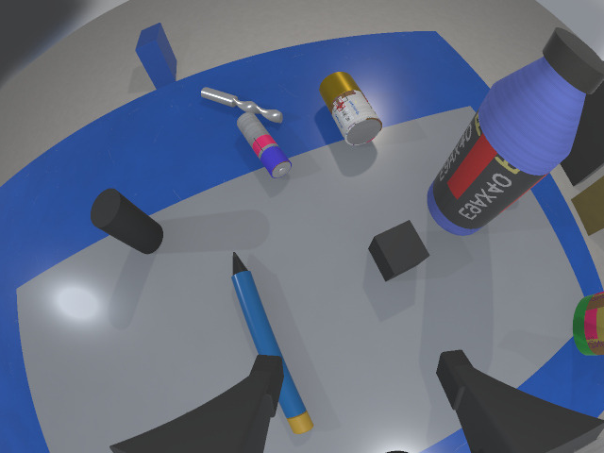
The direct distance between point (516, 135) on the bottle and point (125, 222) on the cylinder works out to 226 mm.
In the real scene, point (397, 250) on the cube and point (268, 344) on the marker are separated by 99 mm, point to point.
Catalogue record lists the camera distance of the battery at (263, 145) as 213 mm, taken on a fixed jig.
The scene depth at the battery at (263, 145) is 213 mm.
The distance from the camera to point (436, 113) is 241 mm.
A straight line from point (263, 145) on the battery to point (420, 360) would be 194 mm long.
